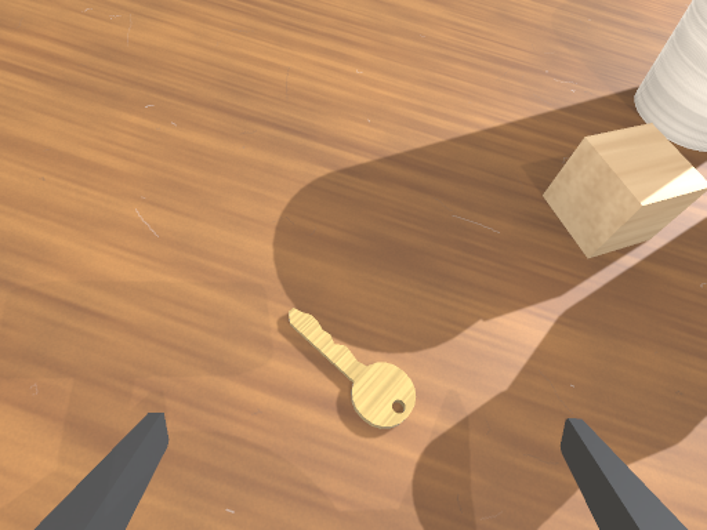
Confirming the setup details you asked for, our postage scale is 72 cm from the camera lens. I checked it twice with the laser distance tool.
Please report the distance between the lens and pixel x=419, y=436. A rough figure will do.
About 14 cm
